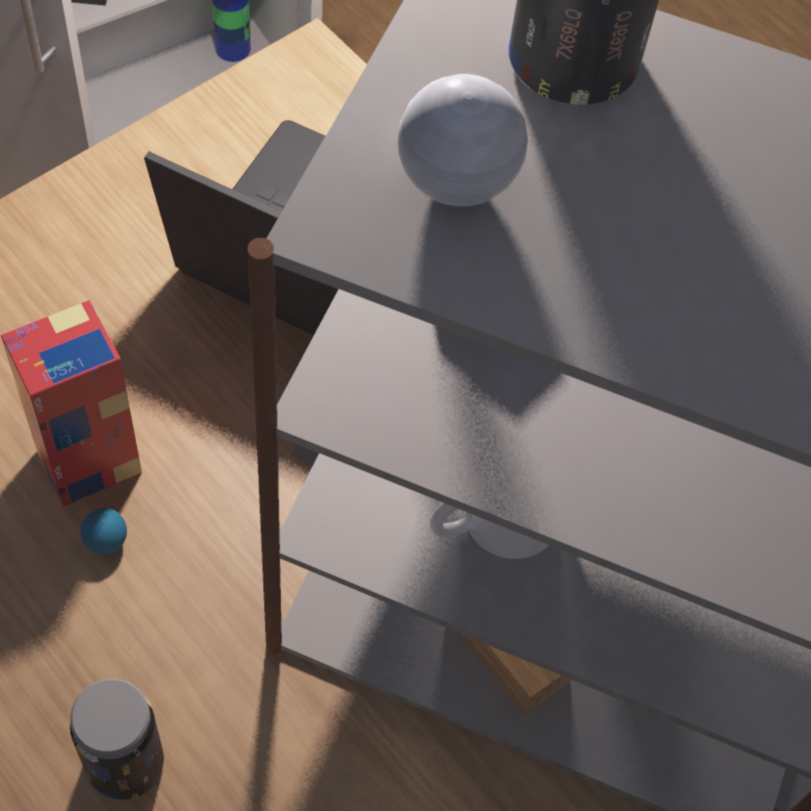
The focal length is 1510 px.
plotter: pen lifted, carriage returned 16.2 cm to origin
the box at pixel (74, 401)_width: 8.5 cm.
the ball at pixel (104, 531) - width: 3.9 cm.
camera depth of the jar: 110.6 cm.
